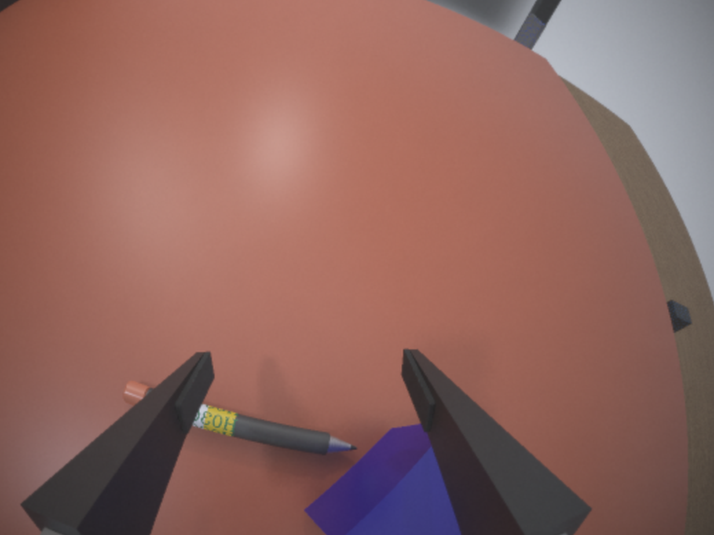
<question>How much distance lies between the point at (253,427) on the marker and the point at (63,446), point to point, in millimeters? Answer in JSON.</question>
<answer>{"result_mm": 101}</answer>
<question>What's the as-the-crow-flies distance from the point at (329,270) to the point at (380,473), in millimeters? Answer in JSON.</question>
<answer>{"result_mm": 119}</answer>
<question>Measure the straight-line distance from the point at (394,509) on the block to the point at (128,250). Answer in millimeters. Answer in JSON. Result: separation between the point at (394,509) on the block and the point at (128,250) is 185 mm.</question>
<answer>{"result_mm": 185}</answer>
